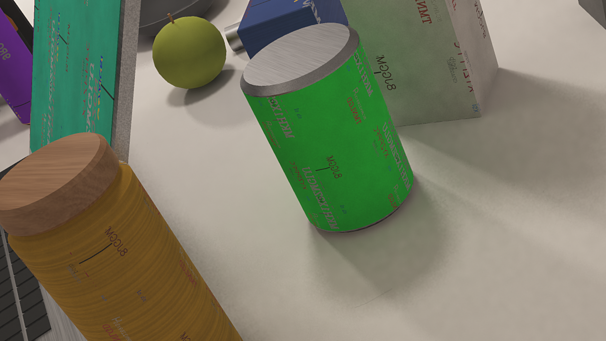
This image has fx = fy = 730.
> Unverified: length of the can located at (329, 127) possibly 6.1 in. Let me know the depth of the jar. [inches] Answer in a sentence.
Along the camera's viewing axis, the jar is 12.2 in out.
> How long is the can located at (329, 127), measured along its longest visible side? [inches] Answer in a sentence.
The true length of the can located at (329, 127), not its pixel size, is 5 in.
